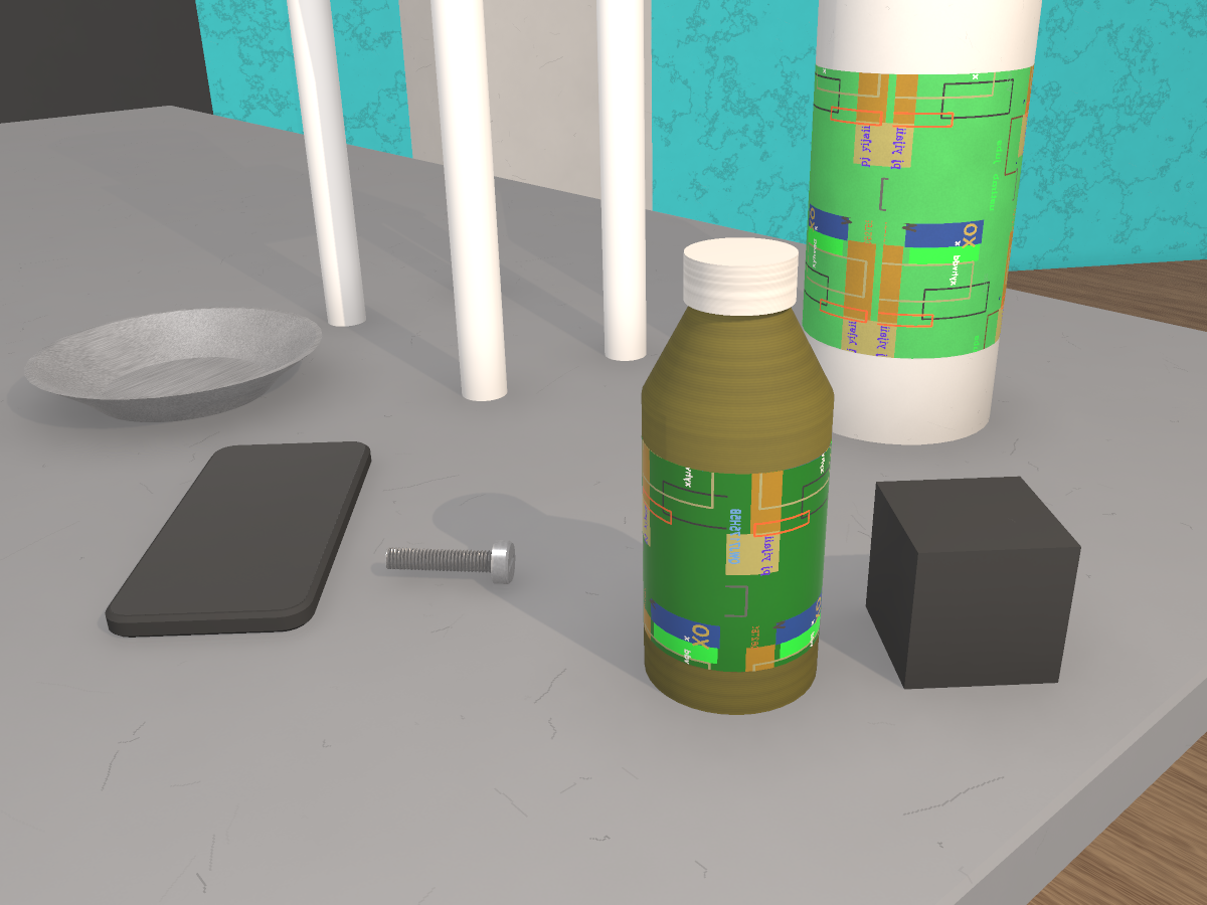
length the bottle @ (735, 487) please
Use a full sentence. The overall length of the bottle @ (735, 487) works out to 0.135 m.
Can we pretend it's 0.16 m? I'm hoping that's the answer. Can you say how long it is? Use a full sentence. Along its longest axis, the bottle @ (735, 487) measures 0.135 m.
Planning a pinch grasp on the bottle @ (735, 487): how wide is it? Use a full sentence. The span of the bottle @ (735, 487) from edge to edge is 0.051 m.
